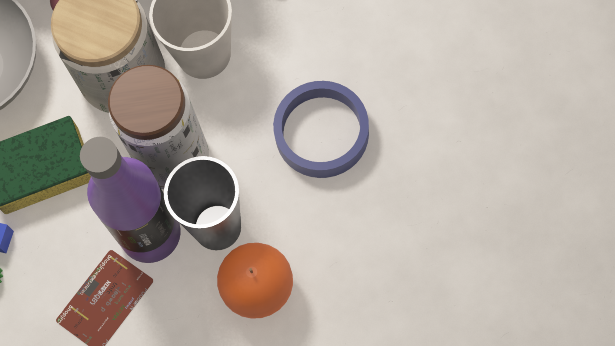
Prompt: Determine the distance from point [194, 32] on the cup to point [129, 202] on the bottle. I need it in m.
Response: Approximately 0.277 m.

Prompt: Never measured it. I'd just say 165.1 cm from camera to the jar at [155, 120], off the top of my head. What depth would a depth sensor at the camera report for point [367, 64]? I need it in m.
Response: Roughly 1.248 m from the viewpoint.

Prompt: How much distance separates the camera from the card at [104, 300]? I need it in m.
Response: Around 1.185 m.

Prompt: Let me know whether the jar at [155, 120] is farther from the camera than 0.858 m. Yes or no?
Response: Yes

